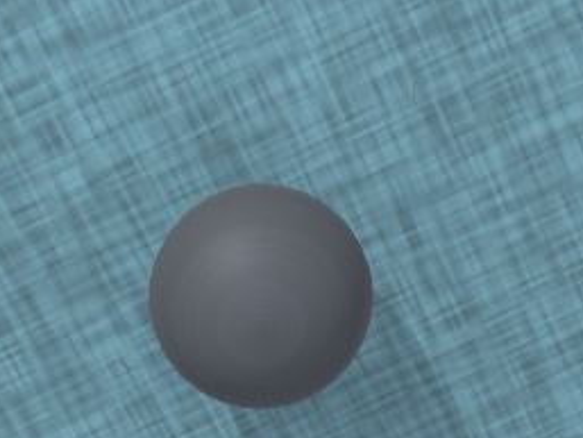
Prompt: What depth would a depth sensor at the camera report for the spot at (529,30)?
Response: ~11 inches.

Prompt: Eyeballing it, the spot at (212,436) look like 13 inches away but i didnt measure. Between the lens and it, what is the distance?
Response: ~12 inches.

